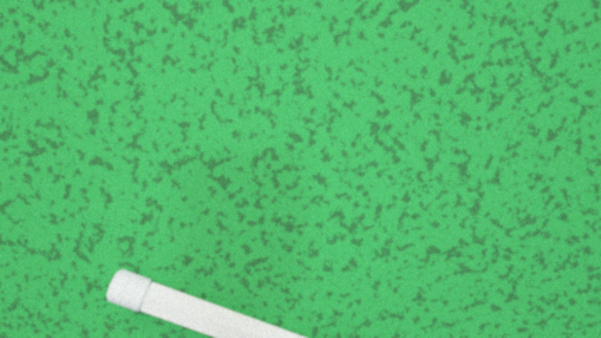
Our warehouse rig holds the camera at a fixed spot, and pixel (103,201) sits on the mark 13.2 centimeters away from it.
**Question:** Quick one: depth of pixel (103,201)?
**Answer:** 13.2 centimeters

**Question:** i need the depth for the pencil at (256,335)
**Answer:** 13.2 centimeters

